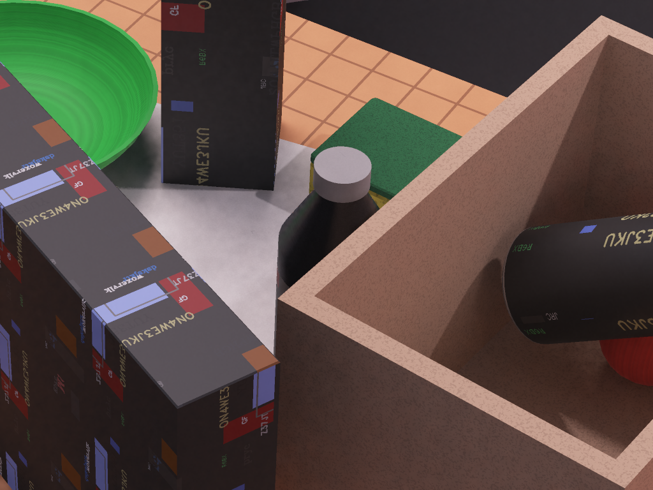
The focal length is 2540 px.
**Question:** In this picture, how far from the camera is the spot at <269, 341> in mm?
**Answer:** The depth is 1468 millimetres.

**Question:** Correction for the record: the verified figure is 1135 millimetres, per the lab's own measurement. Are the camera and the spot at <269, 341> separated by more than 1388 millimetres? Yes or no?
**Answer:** No.

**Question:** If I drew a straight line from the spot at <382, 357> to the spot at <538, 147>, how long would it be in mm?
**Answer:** Straight line: 179 millimetres.

